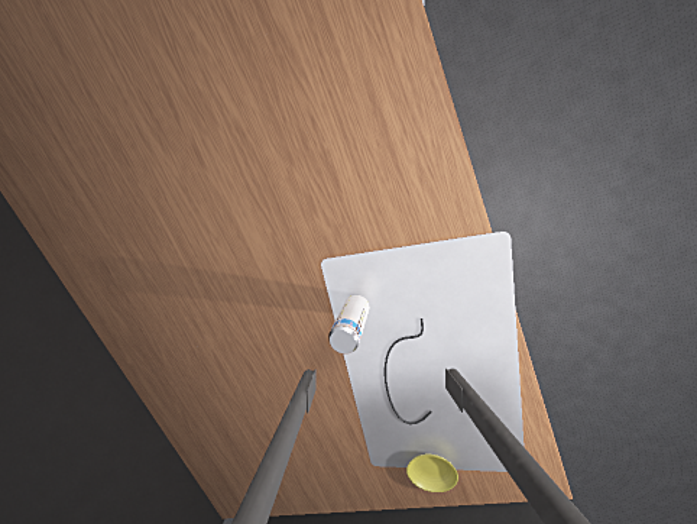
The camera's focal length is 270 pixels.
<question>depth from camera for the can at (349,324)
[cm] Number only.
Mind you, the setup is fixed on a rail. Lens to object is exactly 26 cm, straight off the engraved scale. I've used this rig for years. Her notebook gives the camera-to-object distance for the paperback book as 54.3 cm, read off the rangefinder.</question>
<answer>26</answer>
